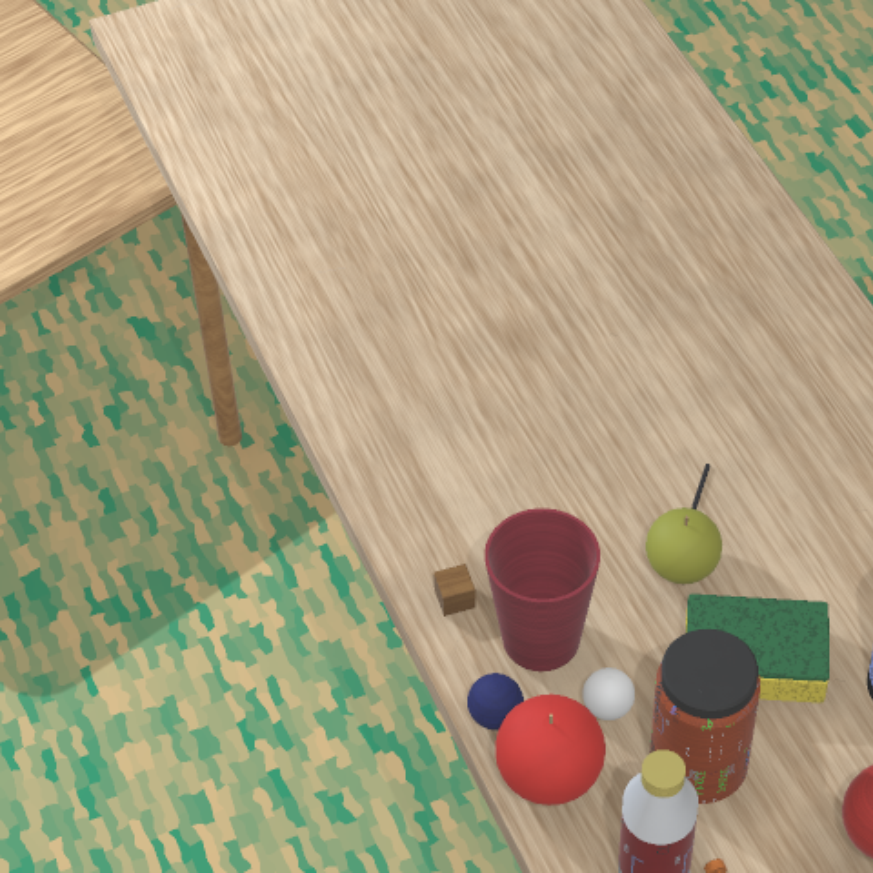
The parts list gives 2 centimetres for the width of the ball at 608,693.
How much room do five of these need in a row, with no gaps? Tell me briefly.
That comes to 10 centimetres.

